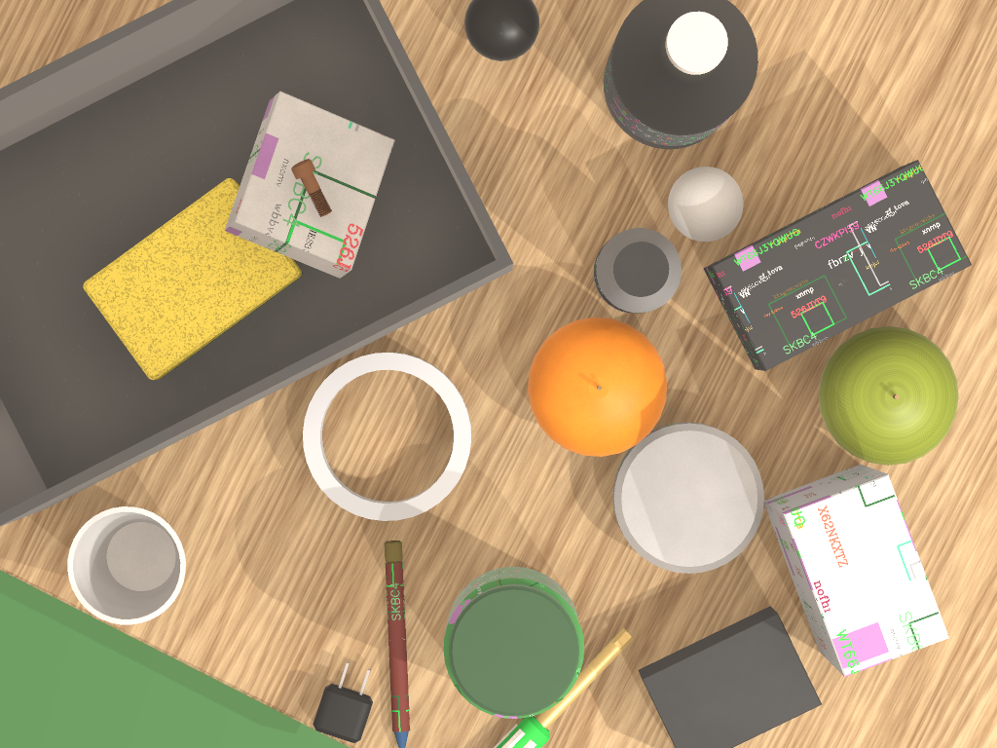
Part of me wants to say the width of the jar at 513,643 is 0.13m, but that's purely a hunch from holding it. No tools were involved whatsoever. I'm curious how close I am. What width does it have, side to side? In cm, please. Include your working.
Distance from the camera ≈ 200.7 cm
Opposite edges: (444, 642), (583, 642)
Apparent span = 583 - 444 = 139 px
Focal length ≈ 3710 px
Real span = distance from the camera × apparent span / focal length = 200.7 × 139 / 3710 = 7.5 cm
